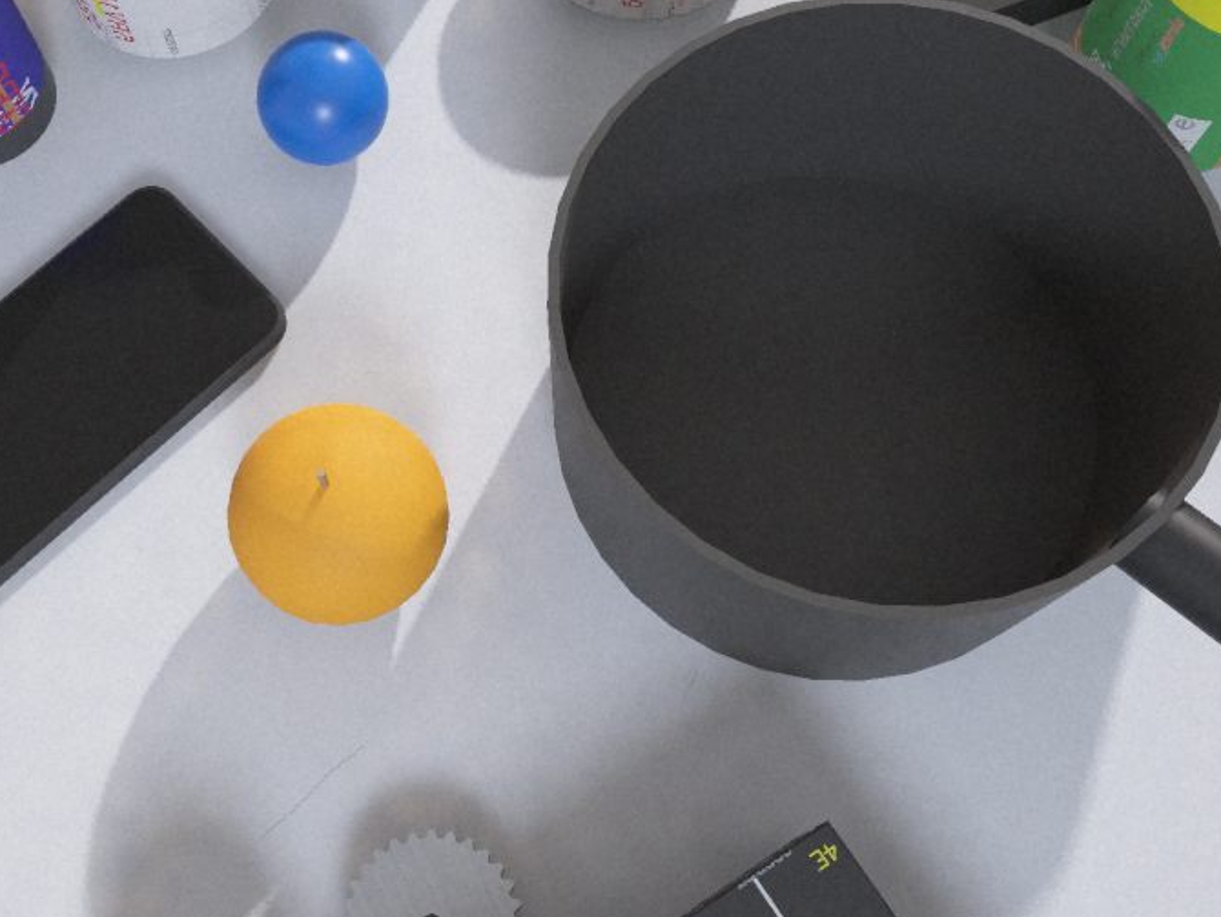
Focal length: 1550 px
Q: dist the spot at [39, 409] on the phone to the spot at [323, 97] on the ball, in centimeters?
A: 13.2cm.
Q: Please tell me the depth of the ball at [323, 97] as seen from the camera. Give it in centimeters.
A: 48cm.
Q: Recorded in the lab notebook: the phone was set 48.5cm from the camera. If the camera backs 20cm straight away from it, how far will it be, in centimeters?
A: 68.5cm.
